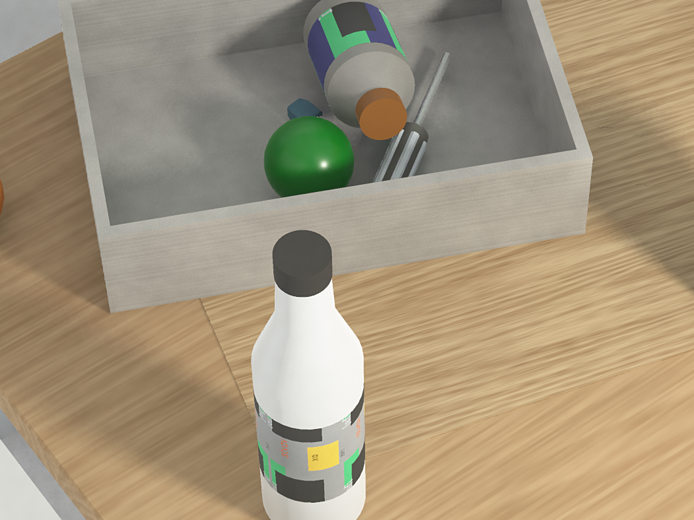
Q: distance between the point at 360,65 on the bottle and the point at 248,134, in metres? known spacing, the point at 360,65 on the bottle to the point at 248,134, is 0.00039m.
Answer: About 0.1m, going by the photo. Is 0.00039m a typo?
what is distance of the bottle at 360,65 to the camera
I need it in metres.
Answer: 1.49m
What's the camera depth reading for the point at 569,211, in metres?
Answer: 1.48m
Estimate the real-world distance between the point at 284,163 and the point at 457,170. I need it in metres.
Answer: 0.11m
